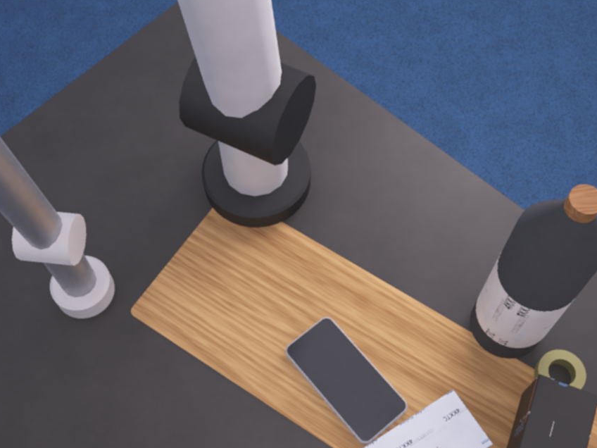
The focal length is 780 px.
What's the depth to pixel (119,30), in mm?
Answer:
I'd say 2233 mm.
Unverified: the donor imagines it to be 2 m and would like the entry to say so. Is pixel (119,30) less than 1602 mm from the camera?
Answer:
no
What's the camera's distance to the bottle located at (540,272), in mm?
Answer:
732 mm, roughly.
